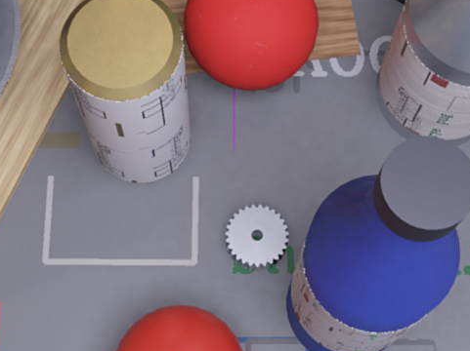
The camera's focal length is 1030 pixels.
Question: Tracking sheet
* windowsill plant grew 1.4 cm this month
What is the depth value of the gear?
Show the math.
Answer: Real size ~ 3.1 cm
Opposite edges: (226, 237), (286, 237)
Apparent size = 286 - 226 = 60 px
Distance = focal length * real size / apparent size = 1030 * 3.1 / 60 = 53.2 cm
